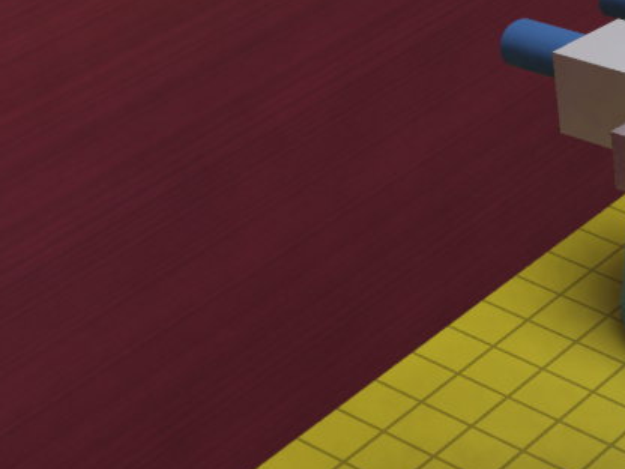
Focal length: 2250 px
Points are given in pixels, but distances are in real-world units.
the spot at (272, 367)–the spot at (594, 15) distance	9.6 inches
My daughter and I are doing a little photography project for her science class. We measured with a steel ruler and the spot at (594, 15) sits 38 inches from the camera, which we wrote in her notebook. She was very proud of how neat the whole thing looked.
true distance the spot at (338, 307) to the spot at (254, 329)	2.1 inches
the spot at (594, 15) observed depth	38 inches
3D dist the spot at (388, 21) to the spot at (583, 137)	14 inches
